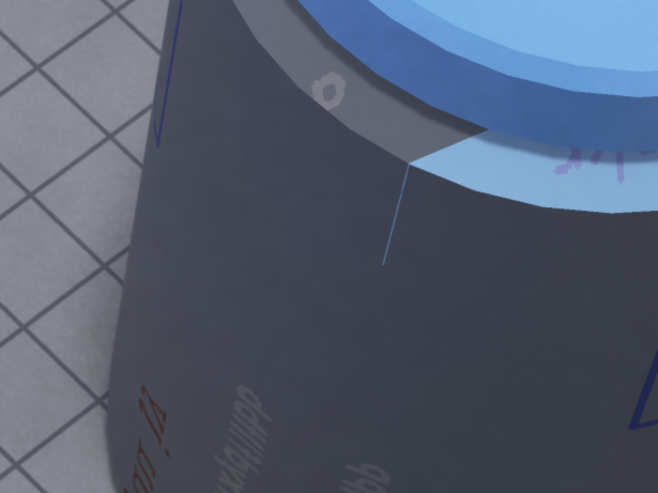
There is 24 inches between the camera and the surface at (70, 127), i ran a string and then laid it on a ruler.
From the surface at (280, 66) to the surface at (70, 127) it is 5.8 inches.
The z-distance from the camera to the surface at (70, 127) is 24 inches.
